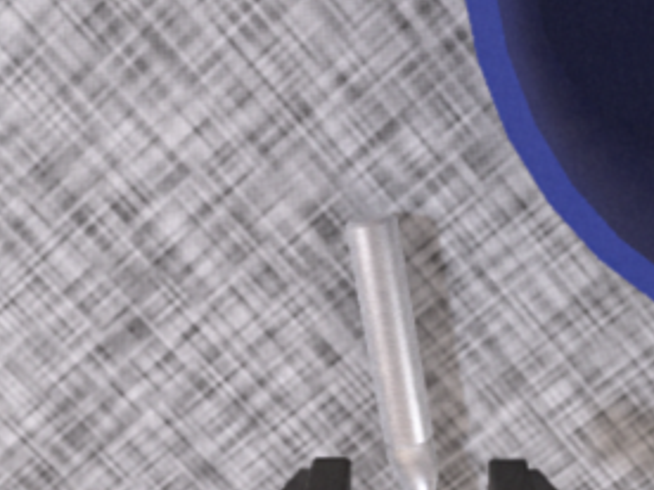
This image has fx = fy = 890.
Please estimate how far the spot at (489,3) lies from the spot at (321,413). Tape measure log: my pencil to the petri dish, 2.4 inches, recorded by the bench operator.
Approximately 5.3 inches.
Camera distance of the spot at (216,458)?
Approximately 8.3 inches.
